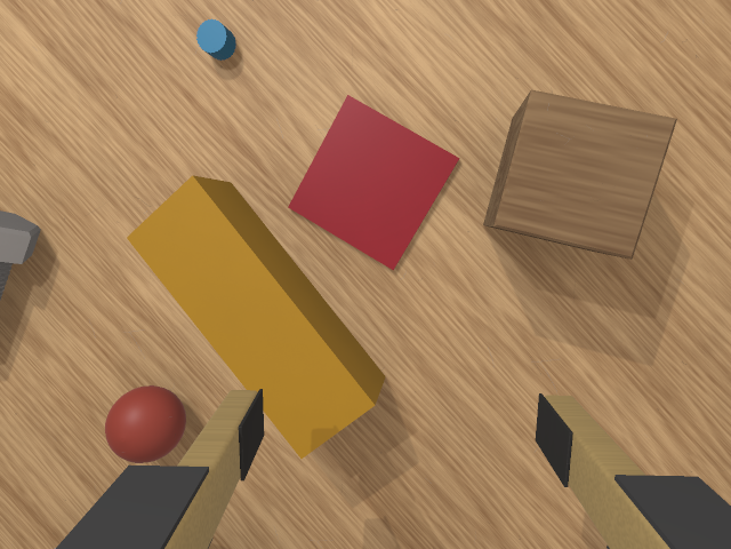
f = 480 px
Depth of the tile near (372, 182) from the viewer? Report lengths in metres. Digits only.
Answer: 0.241
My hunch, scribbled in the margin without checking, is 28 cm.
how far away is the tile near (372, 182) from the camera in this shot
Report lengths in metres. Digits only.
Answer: 0.241
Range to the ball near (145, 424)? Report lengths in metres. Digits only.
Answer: 0.24
